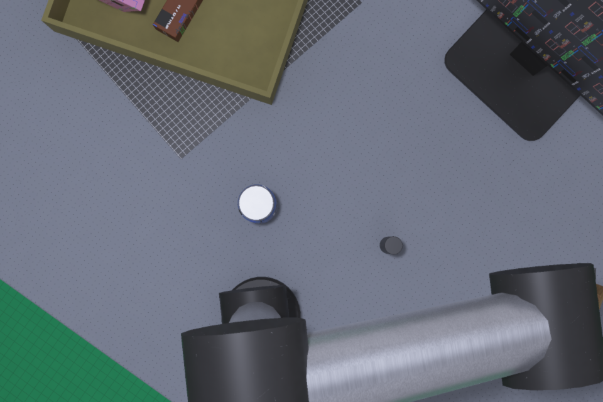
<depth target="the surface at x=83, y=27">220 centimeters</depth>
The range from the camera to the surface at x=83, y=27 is 220 centimeters.
